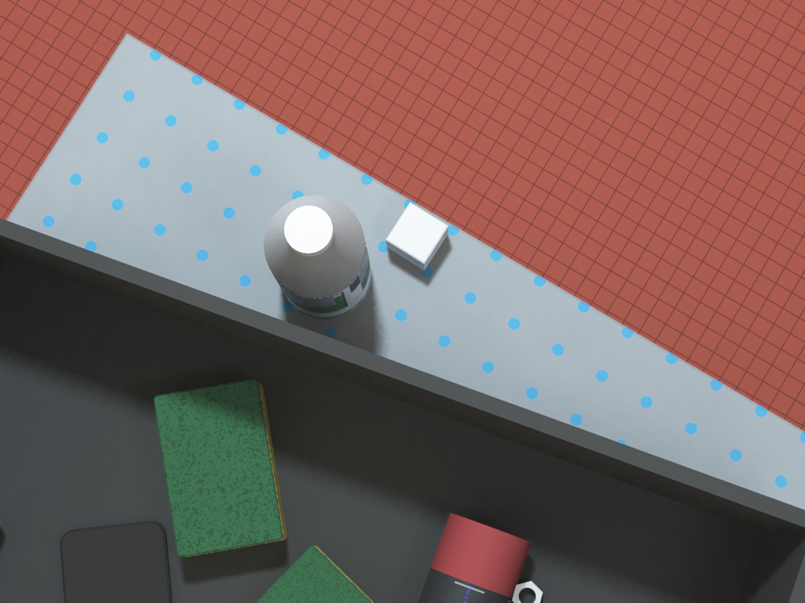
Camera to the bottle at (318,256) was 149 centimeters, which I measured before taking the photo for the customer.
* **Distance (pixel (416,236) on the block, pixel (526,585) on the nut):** 36 centimeters
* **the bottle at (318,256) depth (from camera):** 149 centimeters
